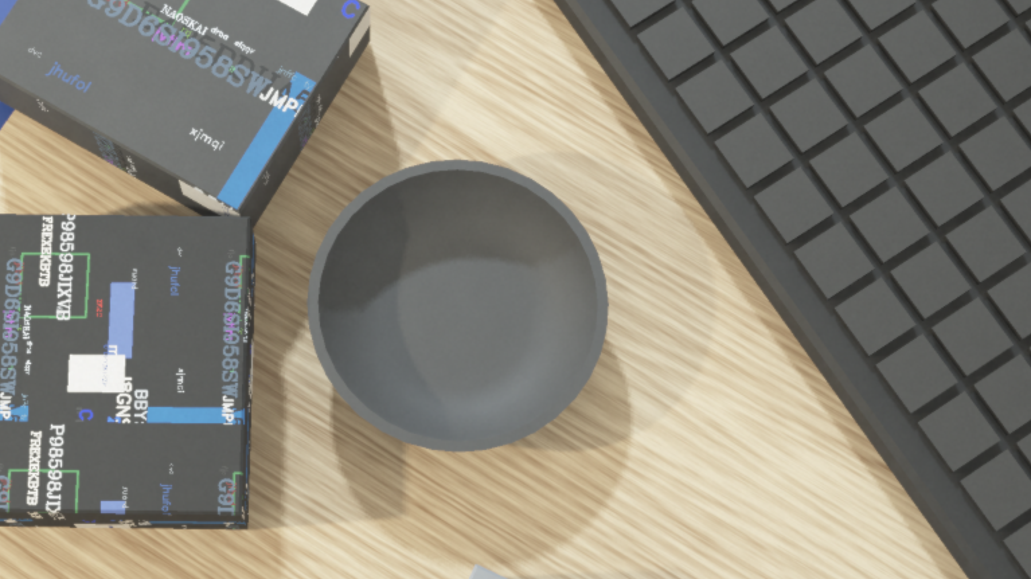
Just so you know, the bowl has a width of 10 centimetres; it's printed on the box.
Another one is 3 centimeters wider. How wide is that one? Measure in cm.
13 centimeters
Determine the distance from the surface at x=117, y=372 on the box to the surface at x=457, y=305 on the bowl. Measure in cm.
12.1 centimeters
